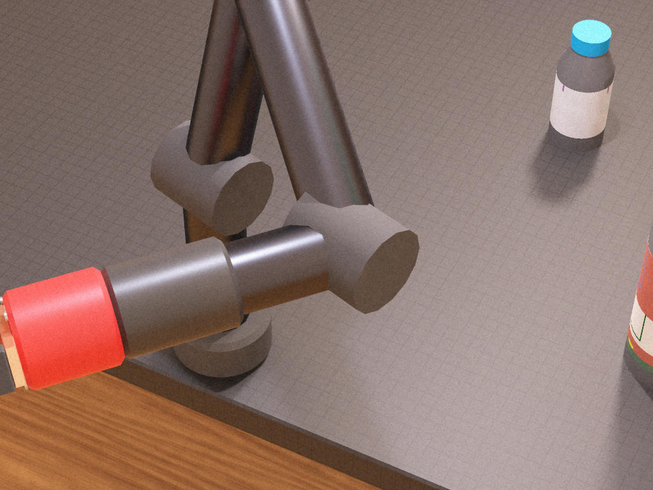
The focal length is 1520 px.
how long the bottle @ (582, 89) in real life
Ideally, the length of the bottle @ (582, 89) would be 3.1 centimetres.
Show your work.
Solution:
Distance from the camera ≈ 121.1 cm
Endpoints: (572, 151), (594, 20)
Size in the image = √((594 - 572)² + (151 - 20)²) = 133 px
True size = distance from the camera · size in the image / focal length = 121.1 · 133 / 1520 = 10.6 cm
